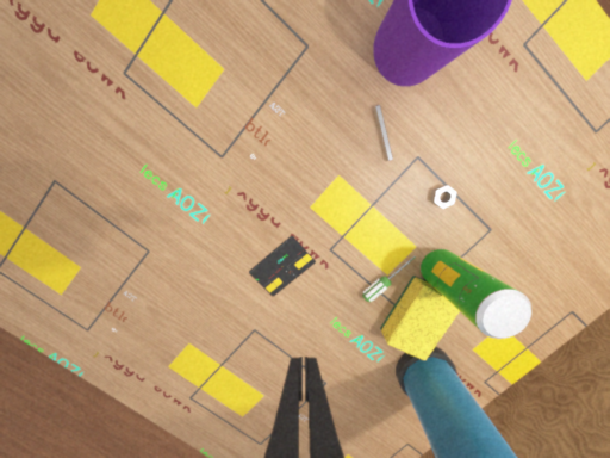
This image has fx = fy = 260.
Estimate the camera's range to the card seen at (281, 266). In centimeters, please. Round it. It's 38 cm away.
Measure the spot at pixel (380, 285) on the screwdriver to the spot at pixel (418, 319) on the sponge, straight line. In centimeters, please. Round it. About 7 cm, straight-line.
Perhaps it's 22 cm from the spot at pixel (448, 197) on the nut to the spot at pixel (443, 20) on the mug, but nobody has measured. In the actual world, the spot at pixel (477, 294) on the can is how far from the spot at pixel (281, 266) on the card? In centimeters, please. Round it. Estimated: 24 cm.
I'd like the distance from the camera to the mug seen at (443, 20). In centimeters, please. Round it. 30 cm, roughly.
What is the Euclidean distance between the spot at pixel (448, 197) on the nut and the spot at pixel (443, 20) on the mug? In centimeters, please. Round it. The distance is about 20 cm.
